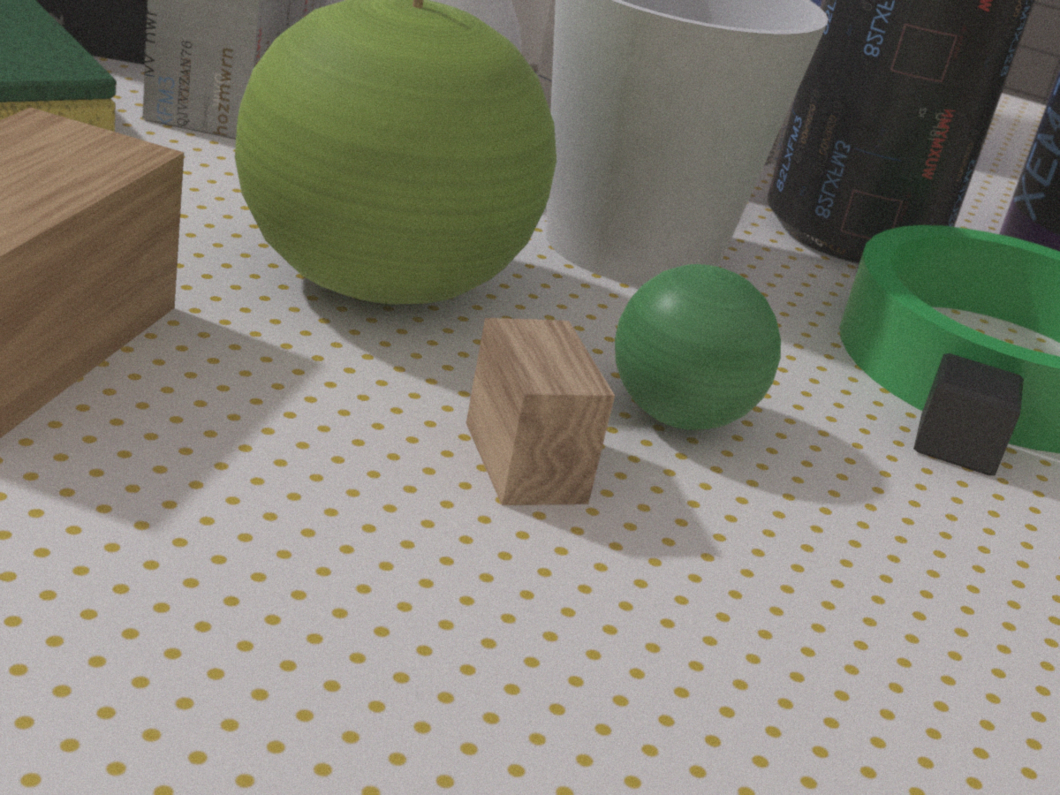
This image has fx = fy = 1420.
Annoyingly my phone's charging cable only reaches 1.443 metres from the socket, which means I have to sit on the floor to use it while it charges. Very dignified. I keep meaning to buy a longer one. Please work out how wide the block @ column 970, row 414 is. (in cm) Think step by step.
Depth: about 34.7 cm
Edges: (927, 399), (1013, 428)
Size in pixels = sqrt((1013 - 927)^2 + (428 - 399)^2) = 91 px
True size = depth * size in pixels / focal length = 34.7 * 91 / 1420 = 2.2 cm
